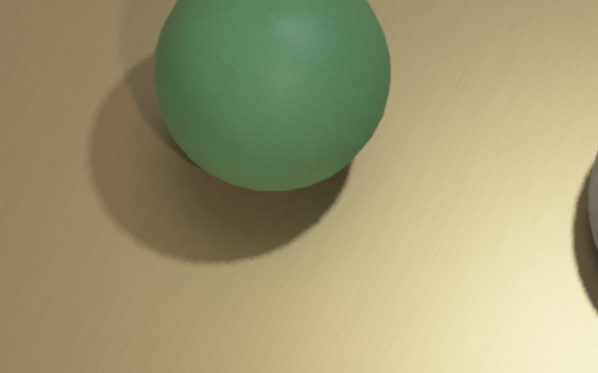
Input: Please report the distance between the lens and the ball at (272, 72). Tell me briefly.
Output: Close to 865 mm.
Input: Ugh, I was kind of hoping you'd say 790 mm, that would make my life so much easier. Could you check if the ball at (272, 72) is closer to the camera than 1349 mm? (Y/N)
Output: Y
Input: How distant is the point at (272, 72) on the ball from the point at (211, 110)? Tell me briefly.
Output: Straight line: 21 mm.
